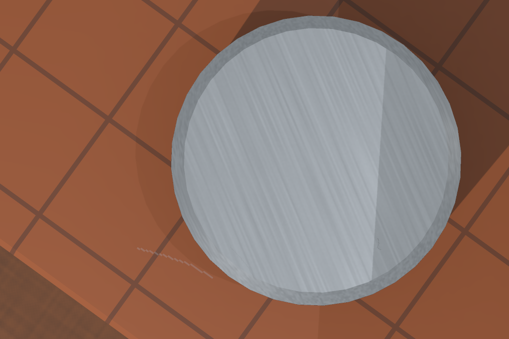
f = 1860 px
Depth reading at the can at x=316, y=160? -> around 54 centimeters
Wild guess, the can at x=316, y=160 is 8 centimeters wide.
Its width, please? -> around 8.4 centimeters
